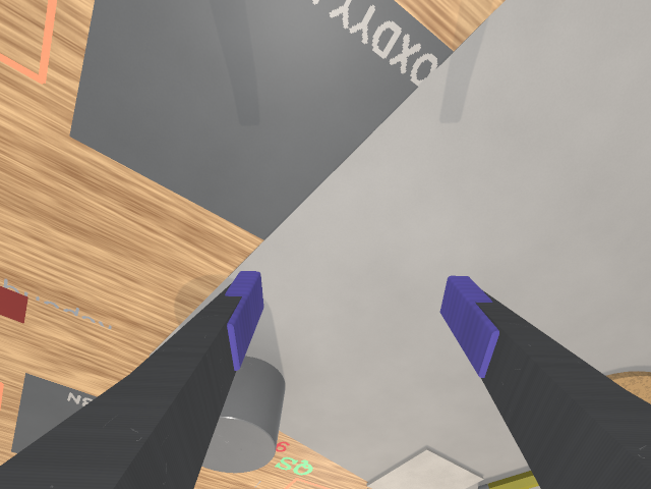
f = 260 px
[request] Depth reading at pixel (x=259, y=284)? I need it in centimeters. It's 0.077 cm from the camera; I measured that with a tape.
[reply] That 0.077 cm doesn't fit this picture. I'd estimate 10.7 cm.
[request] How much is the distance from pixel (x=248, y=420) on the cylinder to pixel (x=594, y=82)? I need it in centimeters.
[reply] 23.8 cm
